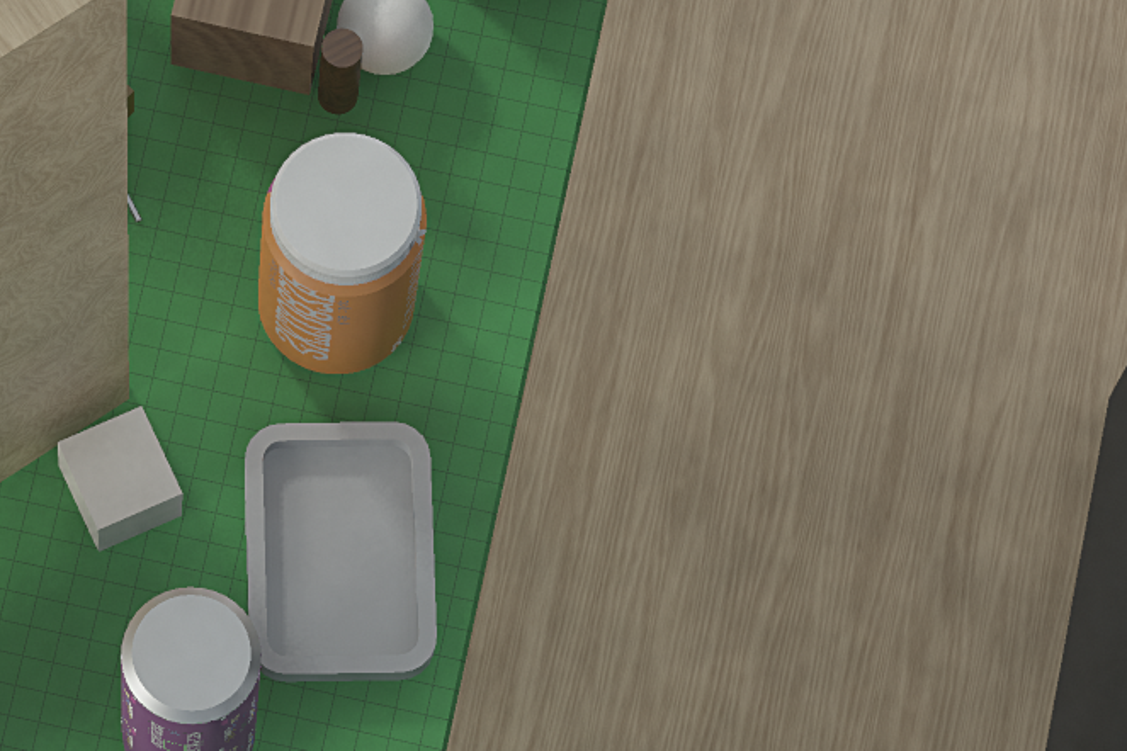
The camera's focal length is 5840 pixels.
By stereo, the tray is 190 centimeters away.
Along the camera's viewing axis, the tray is 190 centimeters out.
